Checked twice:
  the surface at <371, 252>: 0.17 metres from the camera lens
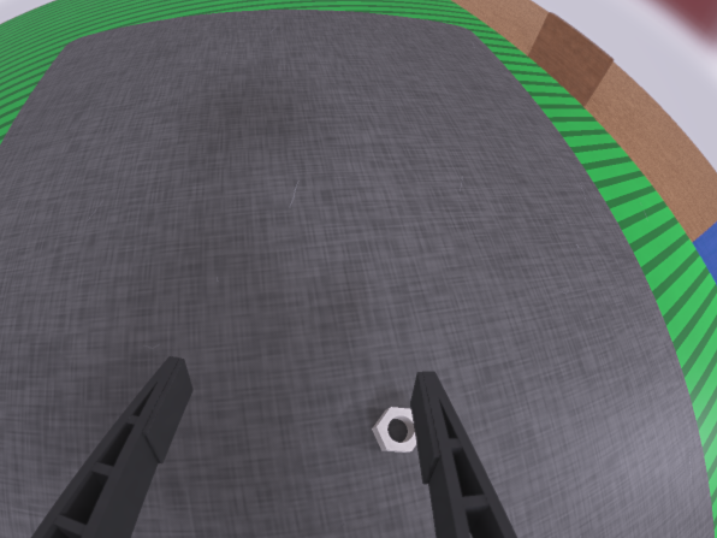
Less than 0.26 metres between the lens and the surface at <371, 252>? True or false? True
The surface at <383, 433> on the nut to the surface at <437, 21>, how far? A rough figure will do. 0.42 metres
